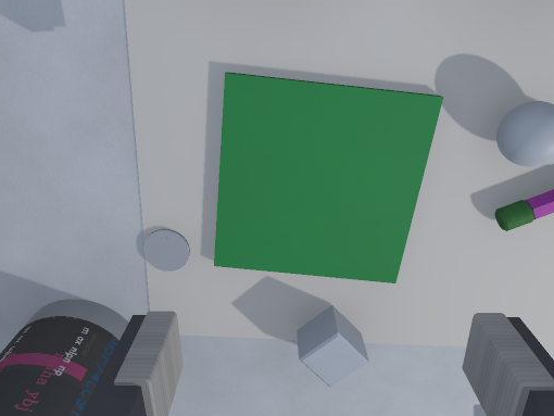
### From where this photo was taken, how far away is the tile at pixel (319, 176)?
around 0.194 m

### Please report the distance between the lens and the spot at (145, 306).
around 0.226 m

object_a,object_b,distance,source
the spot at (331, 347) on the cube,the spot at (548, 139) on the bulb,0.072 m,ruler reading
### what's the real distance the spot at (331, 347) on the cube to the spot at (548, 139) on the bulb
0.072 m

